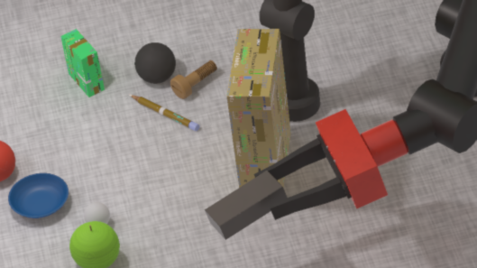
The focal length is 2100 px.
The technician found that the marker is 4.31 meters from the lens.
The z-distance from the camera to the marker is 4.31 meters.
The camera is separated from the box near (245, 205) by 3.87 meters.
